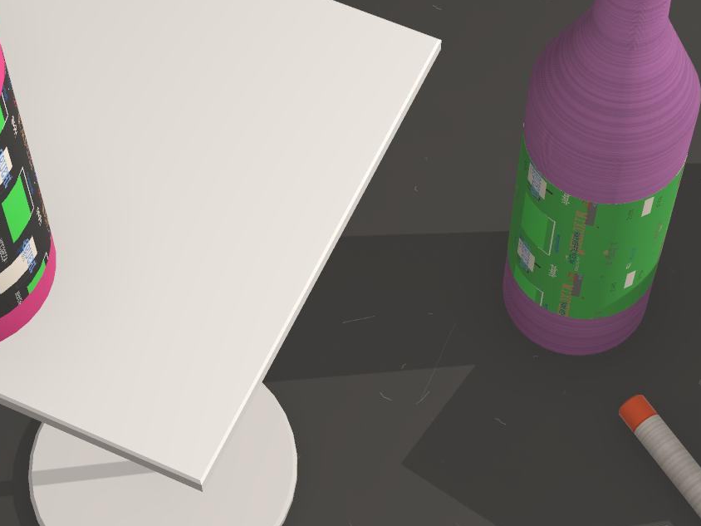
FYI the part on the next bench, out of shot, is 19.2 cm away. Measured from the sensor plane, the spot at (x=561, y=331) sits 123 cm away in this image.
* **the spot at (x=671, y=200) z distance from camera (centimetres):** 113
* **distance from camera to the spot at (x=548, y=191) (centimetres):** 110.8
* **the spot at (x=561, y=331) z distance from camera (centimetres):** 123
